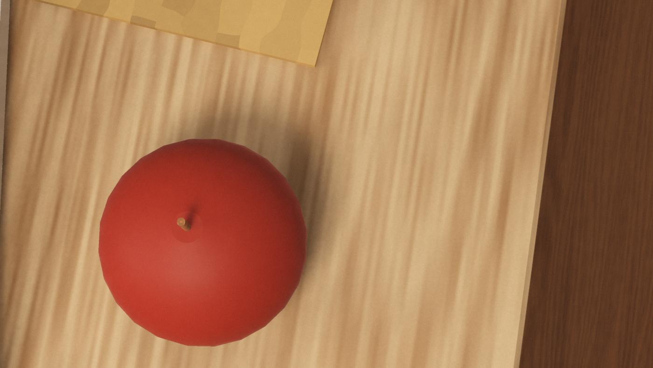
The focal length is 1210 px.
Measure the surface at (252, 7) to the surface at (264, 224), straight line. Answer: 0.103 m
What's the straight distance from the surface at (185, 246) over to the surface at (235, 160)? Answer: 0.033 m
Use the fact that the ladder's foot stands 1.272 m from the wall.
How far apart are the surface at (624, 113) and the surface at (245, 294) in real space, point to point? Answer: 1.085 m
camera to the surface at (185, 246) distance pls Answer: 0.362 m
